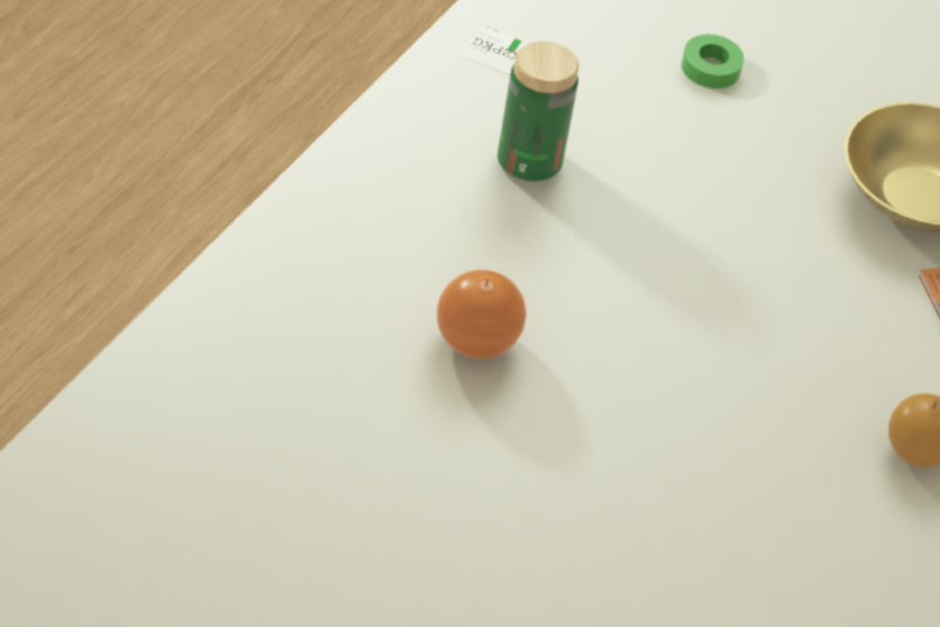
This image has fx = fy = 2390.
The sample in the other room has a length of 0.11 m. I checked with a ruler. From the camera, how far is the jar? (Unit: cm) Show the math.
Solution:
True size ≈ 13.9 cm
Opposite edges: (527, 180), (550, 42)
Size in the image = √((550 − 527)² + (180 − 42)²) = 140 px
Depth = focal length × true size ÷ size in the image = 2390 × 13.9 ÷ 140 = 237.3 cm
